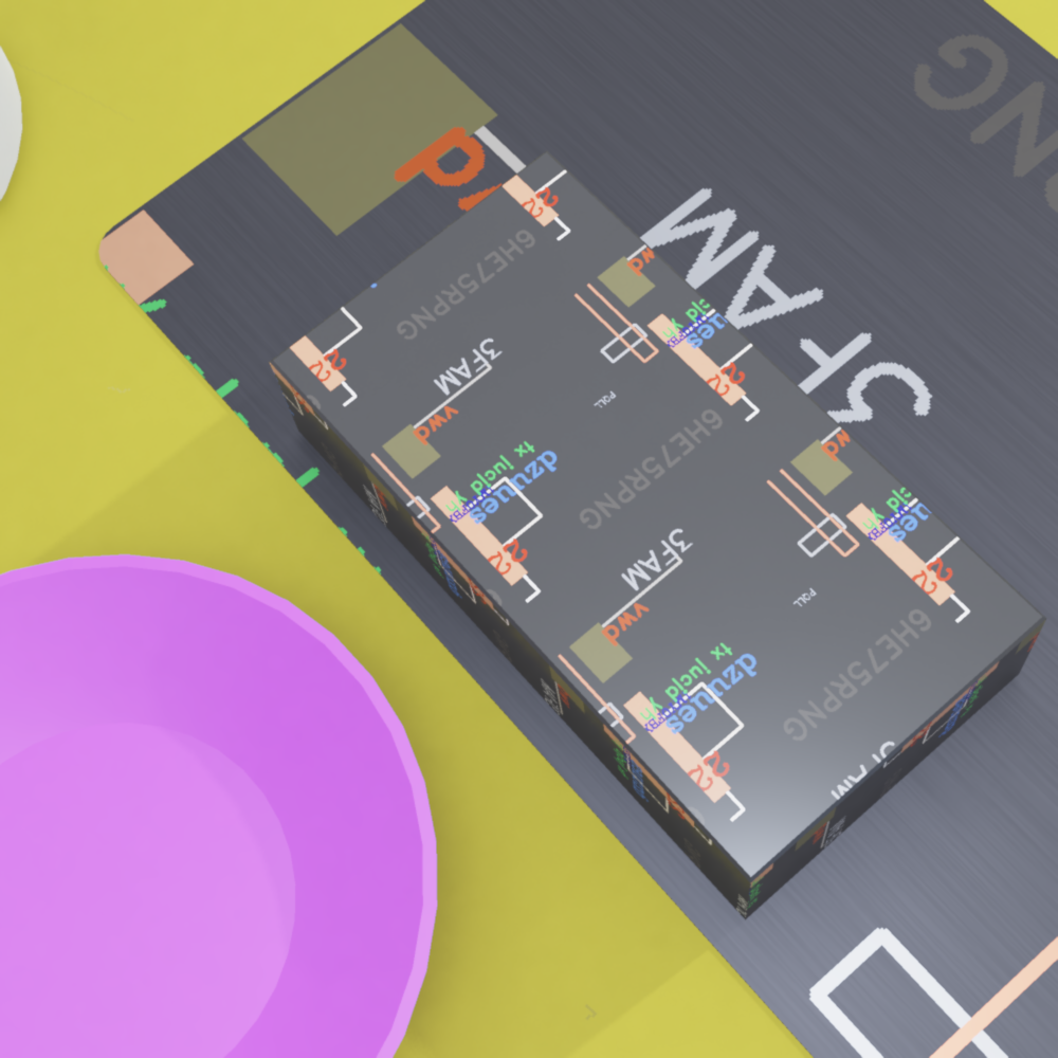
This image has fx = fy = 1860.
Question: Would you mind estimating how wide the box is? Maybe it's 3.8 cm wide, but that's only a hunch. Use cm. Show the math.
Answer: Distance from the camera: about 43.4 cm
Opposite edges: (499, 650), (792, 382)
Size in pixels = sqrt((792 - 499)^2 + (650 - 382)^2) = 397 px
Actual size = distance from the camera * size in pixels / focal length = 43.4 * 397 / 1860 = 9.3 cm
